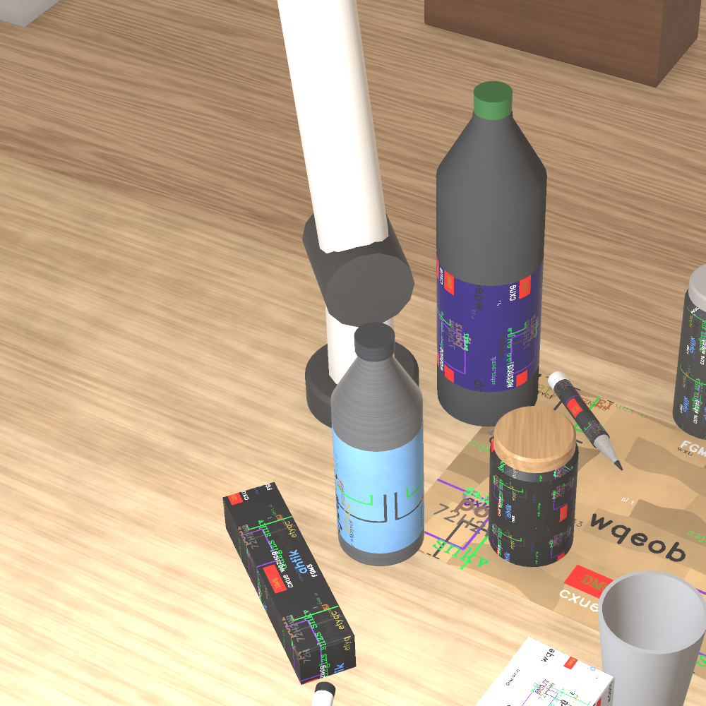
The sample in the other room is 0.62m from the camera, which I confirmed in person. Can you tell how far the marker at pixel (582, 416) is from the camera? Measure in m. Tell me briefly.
Maybe 1.6m.

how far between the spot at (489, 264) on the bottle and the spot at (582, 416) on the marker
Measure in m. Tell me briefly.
roughly 0.18m

